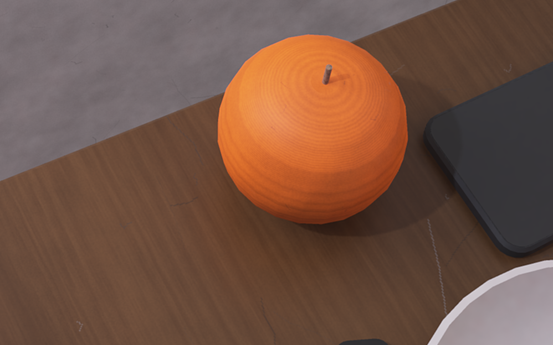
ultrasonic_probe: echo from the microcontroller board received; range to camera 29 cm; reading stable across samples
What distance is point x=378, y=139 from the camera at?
47 cm
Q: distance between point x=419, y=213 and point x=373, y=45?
9 cm
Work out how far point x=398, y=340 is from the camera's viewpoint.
49 cm
